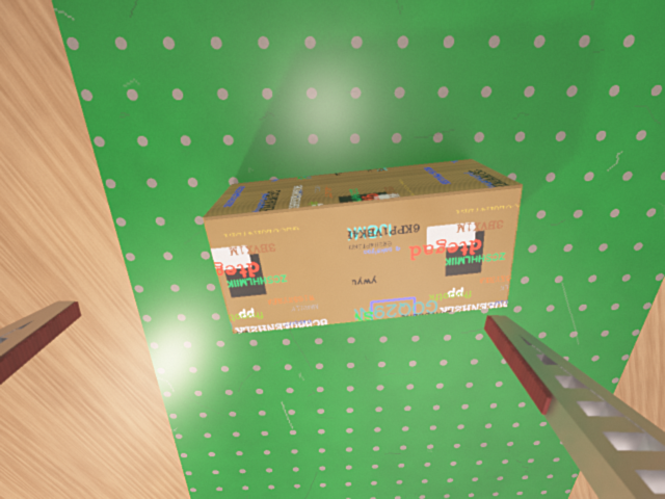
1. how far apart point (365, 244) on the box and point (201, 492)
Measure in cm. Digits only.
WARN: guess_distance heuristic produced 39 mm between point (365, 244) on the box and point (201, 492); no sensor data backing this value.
22.6
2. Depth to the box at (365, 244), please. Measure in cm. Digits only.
12
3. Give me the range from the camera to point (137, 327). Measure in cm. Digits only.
18.5
